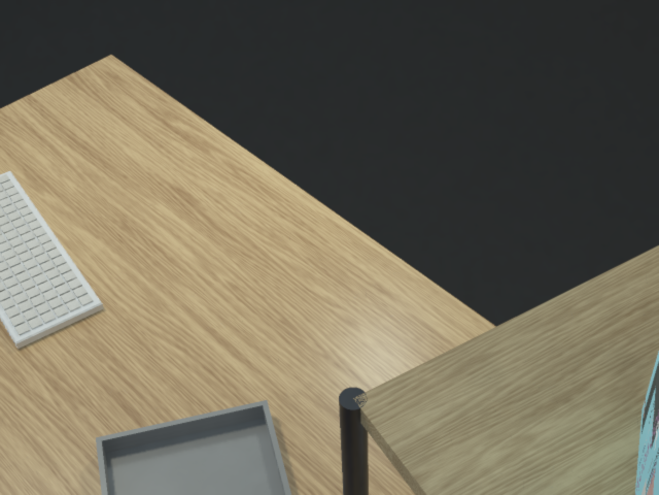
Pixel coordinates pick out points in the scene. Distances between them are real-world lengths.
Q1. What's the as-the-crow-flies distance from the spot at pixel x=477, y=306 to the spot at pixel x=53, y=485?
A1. Approximately 1.51 m.

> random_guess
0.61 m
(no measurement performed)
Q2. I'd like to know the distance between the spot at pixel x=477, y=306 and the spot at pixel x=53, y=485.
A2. Approximately 1.51 m.

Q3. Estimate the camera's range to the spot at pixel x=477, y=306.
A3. Approximately 2.62 m.

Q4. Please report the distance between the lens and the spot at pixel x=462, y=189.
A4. Approximately 2.94 m.

